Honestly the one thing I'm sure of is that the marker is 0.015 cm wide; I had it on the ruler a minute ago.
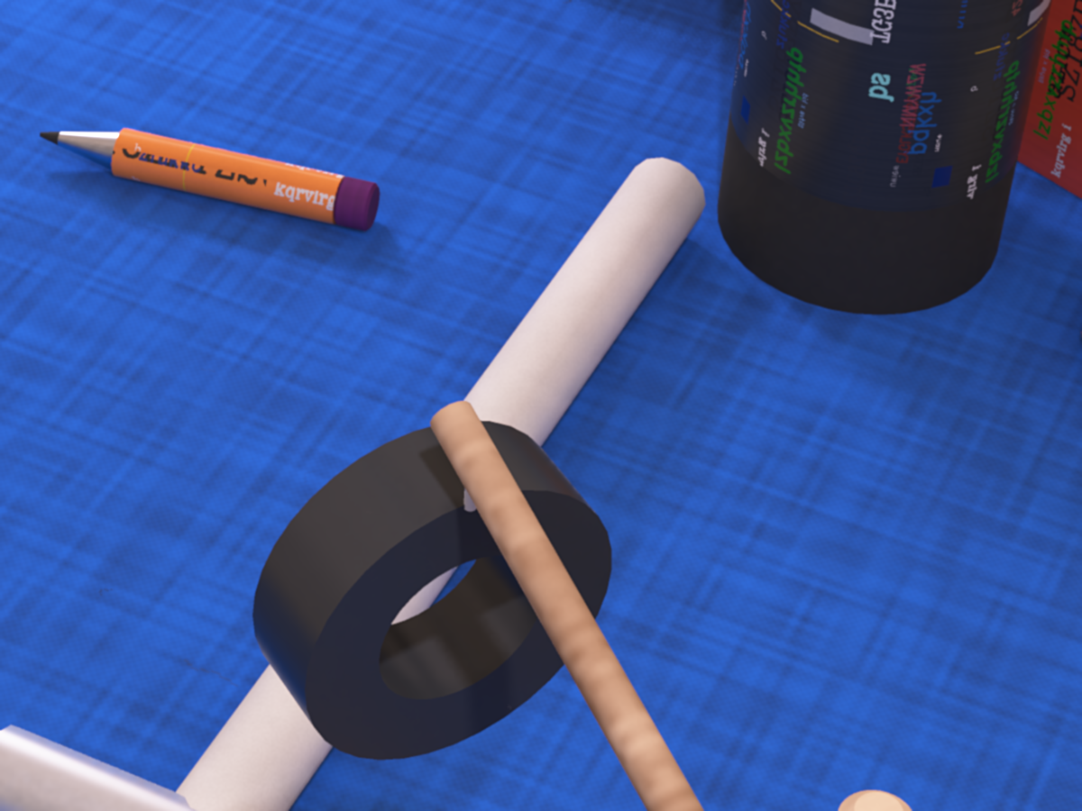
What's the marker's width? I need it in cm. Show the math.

0.015 cm can't be right, so I'll go by the picture.
Distance ≈ 92.5 cm
Edges: (203, 195), (214, 147)
Size in the image = √((214 - 203)² + (195 - 147)²) = 49 px
Focal length ≈ 3040 px
Actual size = distance · size in the image / focal length = 92.5 · 49 / 3040 = 1.5 cm
